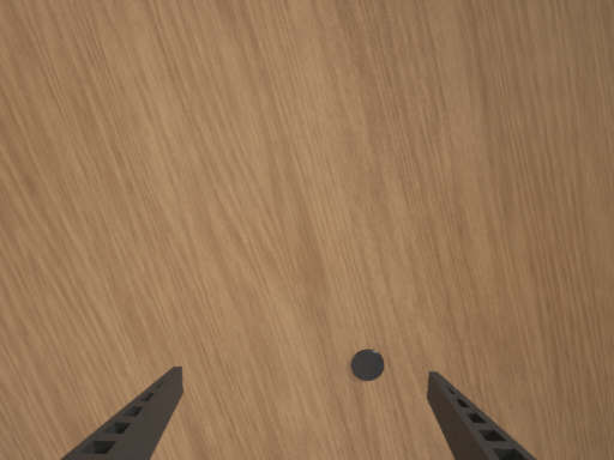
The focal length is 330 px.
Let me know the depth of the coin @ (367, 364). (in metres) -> 0.214
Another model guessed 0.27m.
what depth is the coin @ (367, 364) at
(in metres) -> 0.214
